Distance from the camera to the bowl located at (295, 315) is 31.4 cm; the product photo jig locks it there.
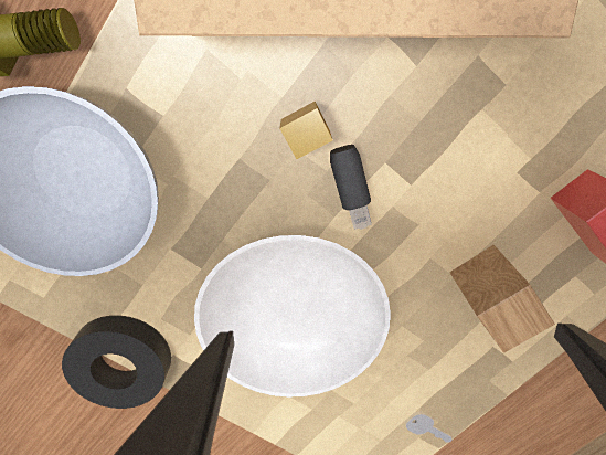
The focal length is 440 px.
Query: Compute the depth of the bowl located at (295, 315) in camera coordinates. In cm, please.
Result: 31.4 cm
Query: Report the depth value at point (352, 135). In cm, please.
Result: about 26.7 cm
